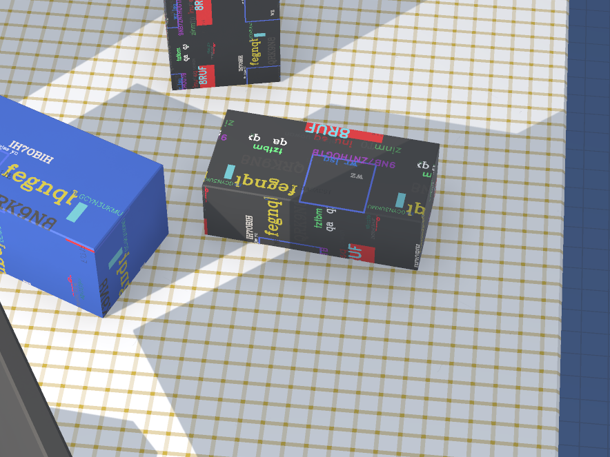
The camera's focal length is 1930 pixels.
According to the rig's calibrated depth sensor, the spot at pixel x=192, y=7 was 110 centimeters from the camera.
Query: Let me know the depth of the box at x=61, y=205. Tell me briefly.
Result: It's 101.7 centimeters away.
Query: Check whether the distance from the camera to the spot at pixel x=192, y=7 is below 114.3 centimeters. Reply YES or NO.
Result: YES
